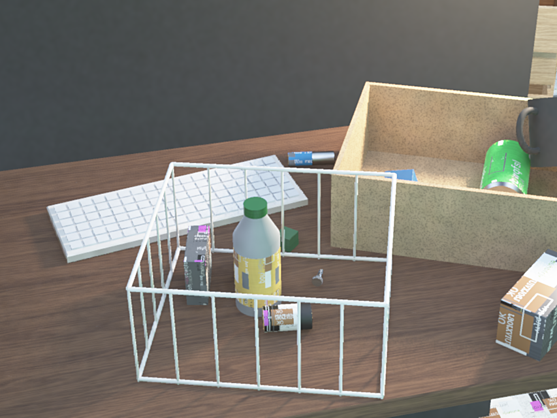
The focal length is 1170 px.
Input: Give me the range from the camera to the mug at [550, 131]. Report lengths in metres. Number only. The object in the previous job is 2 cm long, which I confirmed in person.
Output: 1.64
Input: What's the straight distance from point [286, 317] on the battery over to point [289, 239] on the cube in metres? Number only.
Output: 0.17
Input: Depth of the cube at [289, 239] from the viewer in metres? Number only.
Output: 1.6
